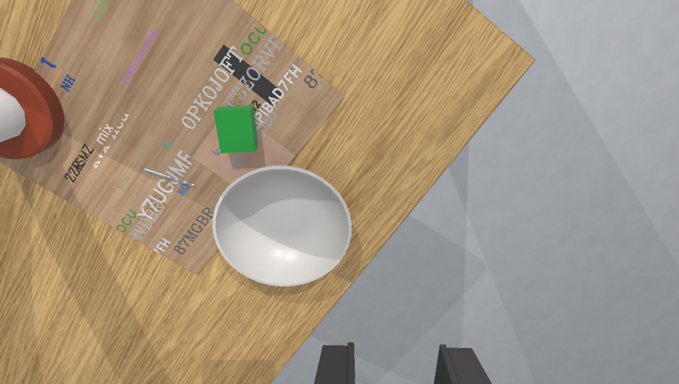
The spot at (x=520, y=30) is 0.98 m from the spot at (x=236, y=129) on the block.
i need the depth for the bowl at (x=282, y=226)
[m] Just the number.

0.406

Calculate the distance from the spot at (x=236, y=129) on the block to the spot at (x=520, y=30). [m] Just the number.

0.98

